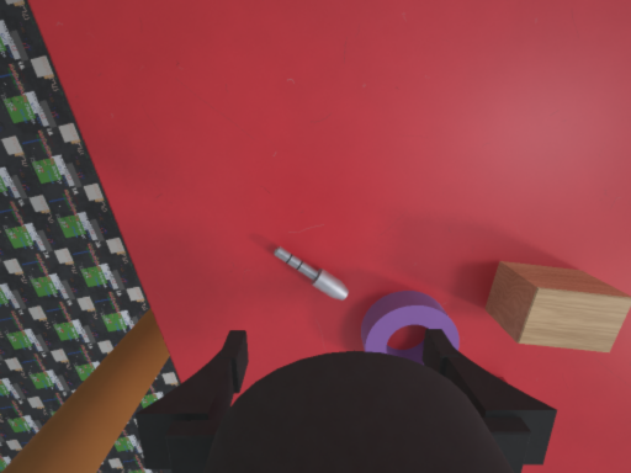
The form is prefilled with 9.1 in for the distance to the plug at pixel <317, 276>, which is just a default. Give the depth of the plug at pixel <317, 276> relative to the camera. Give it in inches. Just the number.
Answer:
8
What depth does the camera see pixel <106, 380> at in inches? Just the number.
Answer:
19.6
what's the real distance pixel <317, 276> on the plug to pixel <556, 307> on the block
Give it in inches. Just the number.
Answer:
5.1
